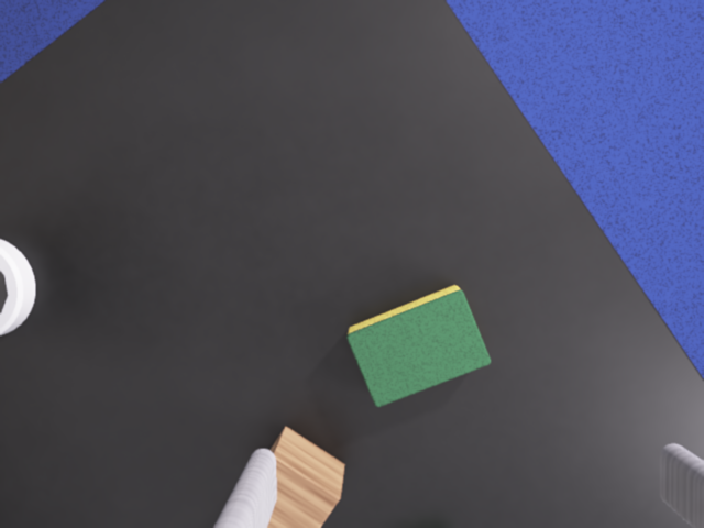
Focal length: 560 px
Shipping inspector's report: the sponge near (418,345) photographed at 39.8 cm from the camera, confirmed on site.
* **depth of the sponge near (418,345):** 39.8 cm
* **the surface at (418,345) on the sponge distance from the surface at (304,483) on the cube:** 12.2 cm
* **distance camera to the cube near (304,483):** 38.3 cm
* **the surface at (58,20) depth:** 106.9 cm
